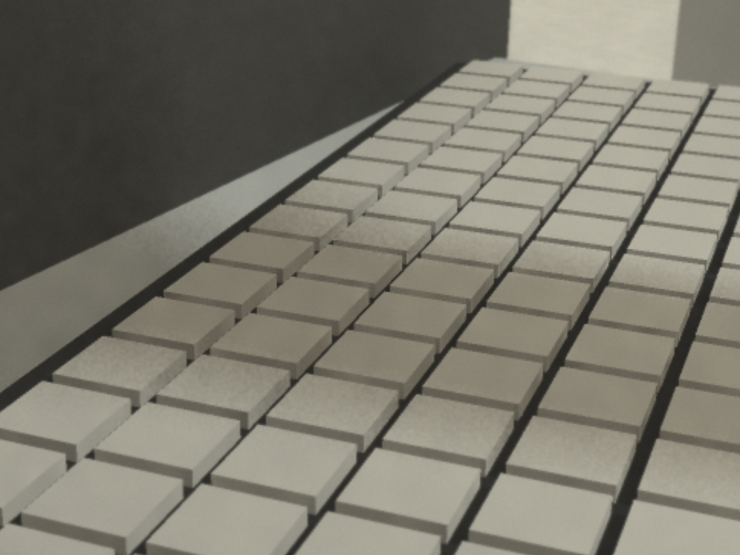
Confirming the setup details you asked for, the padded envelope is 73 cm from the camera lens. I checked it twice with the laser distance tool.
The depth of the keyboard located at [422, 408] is 21.4 cm.
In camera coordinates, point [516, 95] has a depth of 39.8 cm.
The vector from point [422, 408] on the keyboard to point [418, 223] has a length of 8.8 cm.
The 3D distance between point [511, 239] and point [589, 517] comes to 10.8 cm.
